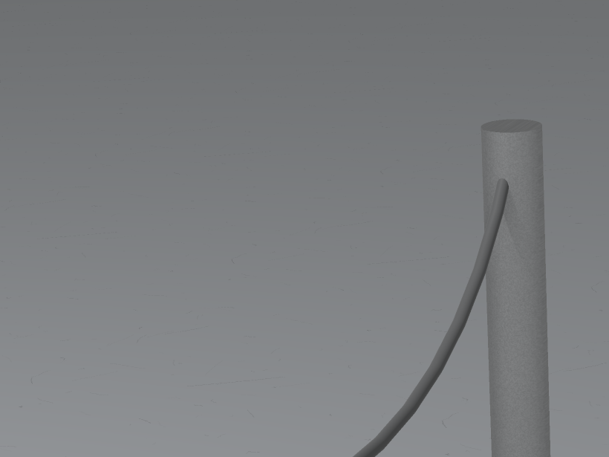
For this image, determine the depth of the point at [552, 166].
53 in

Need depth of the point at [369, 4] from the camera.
76.8 in

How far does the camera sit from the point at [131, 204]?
51.5 in

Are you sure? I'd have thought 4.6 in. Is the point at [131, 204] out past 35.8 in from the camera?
yes

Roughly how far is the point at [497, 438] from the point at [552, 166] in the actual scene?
30.8 in

